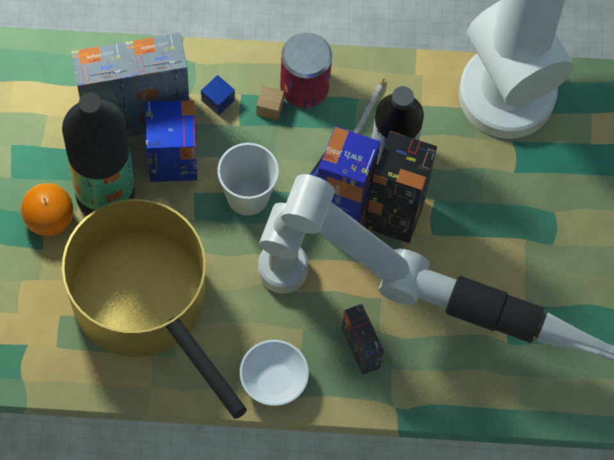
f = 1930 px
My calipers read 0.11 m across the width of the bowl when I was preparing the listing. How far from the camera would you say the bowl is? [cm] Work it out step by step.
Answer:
True size = 11.0 cm, as given
Edge pixels: (240, 372), (307, 372)
Apparent size = 307 − 240 = 67 px
Depth = focal length × true size ÷ apparent size = 1930 × 11.0 ÷ 67 = 316.9 cm
